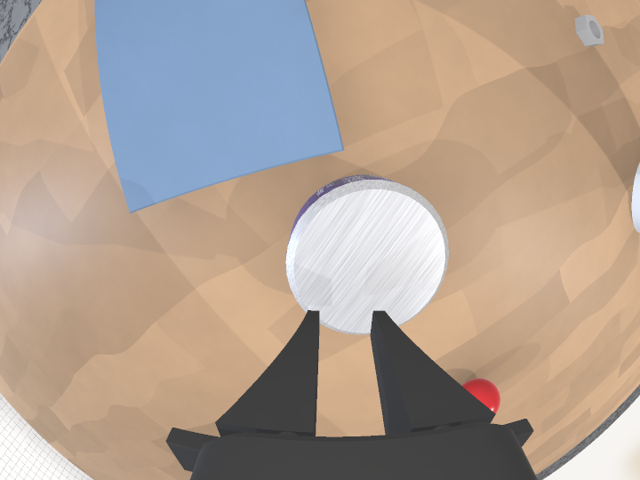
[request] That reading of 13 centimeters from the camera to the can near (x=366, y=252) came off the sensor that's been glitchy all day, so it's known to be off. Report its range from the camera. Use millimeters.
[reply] 136 millimeters
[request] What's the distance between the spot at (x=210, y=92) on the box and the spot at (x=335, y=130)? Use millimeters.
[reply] 57 millimeters
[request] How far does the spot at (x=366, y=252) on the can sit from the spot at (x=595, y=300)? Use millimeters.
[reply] 276 millimeters
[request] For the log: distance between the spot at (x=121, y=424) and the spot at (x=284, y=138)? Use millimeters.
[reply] 350 millimeters
